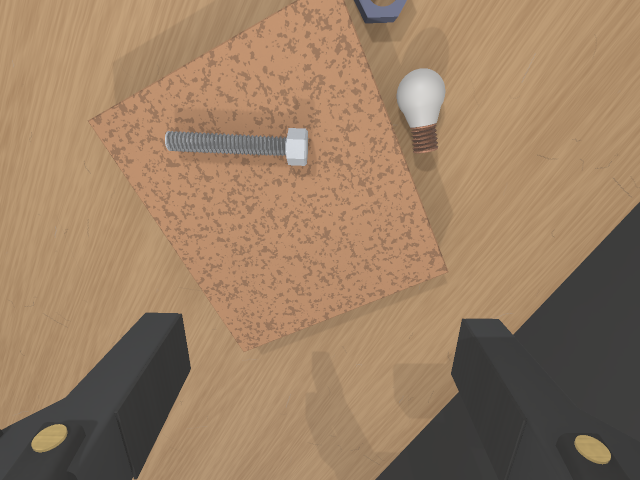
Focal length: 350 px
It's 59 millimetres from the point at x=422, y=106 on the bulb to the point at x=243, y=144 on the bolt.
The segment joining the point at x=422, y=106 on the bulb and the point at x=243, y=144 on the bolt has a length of 59 millimetres.
